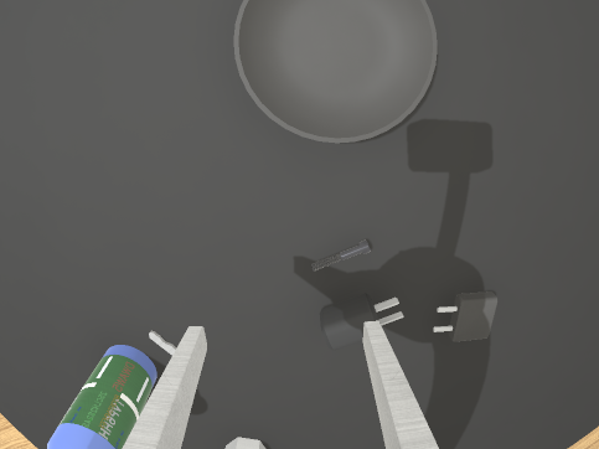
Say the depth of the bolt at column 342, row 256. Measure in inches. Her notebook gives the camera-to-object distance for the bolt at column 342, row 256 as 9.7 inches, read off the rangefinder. 9.7
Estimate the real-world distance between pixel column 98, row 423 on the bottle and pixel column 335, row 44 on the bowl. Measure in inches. 11
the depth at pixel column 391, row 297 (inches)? 10.4
